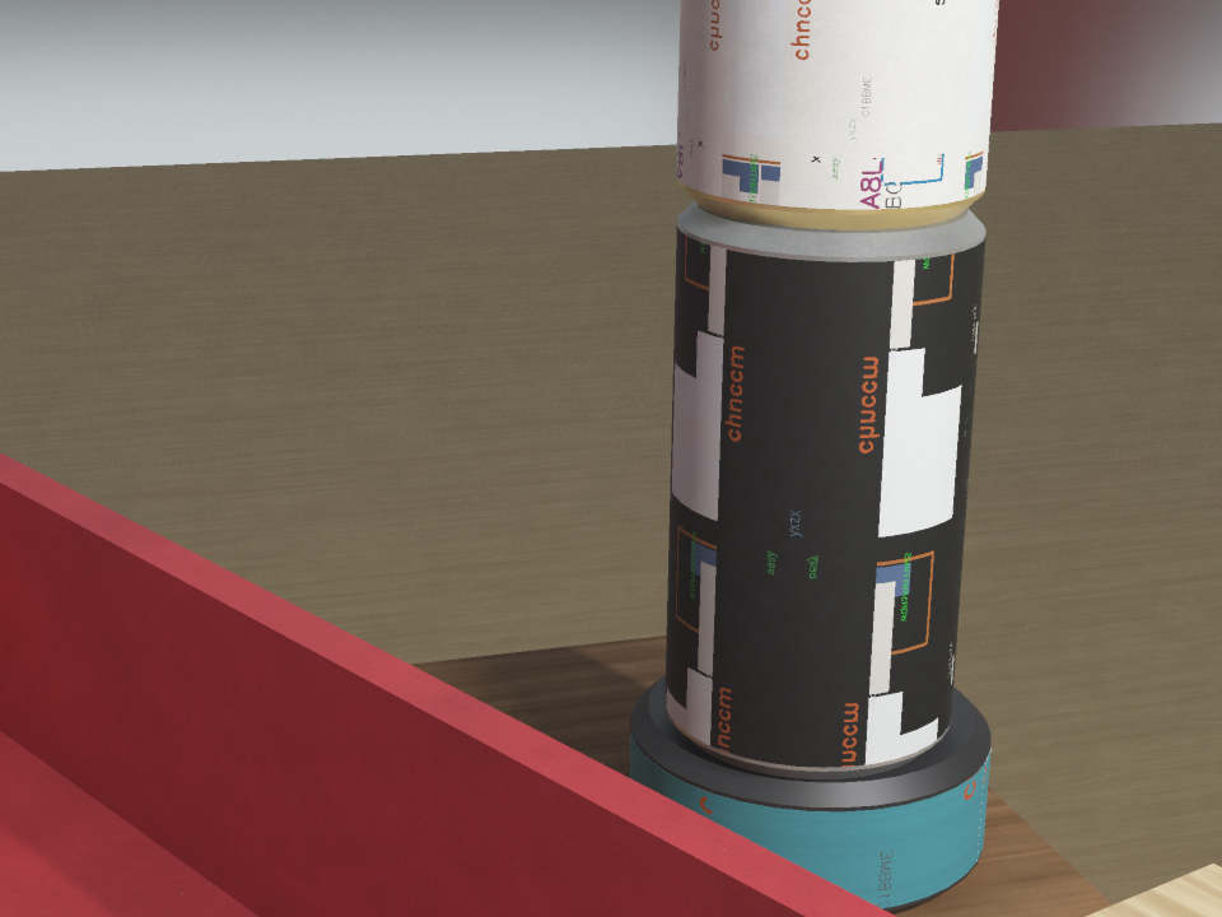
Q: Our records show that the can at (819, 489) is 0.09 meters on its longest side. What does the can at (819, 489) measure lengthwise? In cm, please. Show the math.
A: True span ≈ 9.0 cm (given)
There's nothing to calculate: the length is 9.0 cm.
